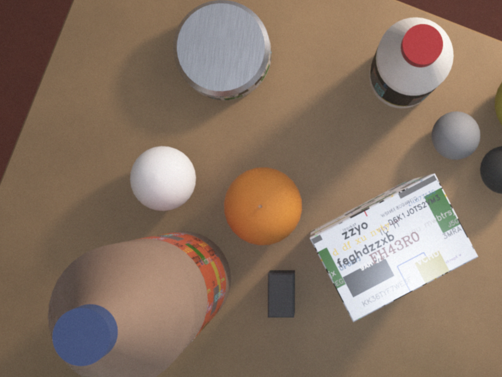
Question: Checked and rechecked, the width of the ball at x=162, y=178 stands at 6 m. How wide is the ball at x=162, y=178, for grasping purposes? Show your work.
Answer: 6 m can't be right, so I'll go by the picture.
Depth ≈ 67.8 cm
Edge pixels: (130, 178), (195, 178)
Span in the image = 195 - 130 = 65 px
Focal length ≈ 790 px
Real span = depth × span in the image / focal length = 67.8 × 65 / 790 = 5.6 cm
